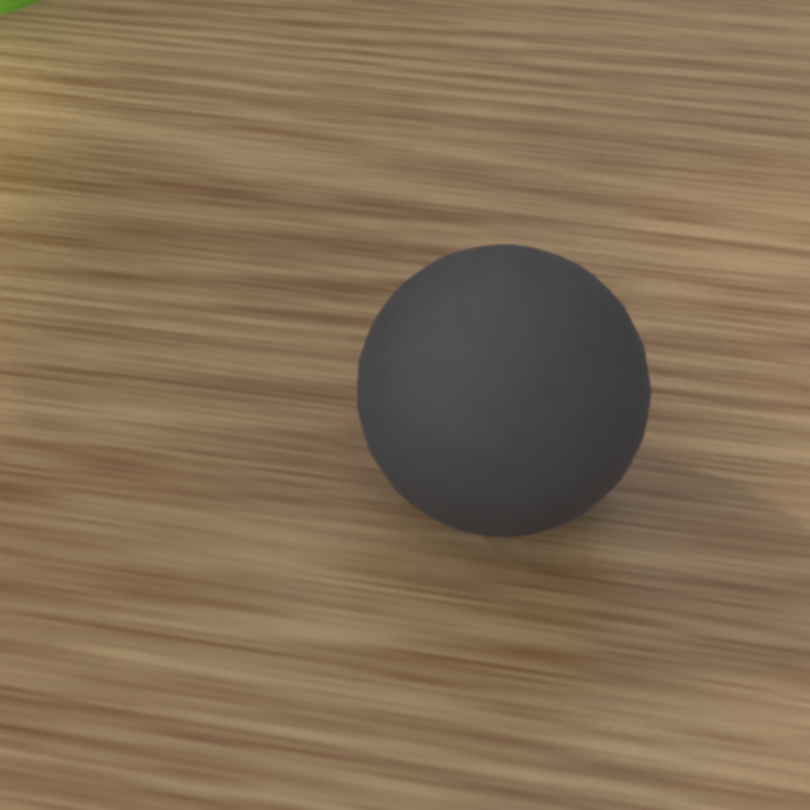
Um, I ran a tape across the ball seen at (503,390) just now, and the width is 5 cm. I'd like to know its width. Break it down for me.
Actual span ≈ 5.0 cm (as stated)
No estimate is needed, so the answer is 5.0 cm.
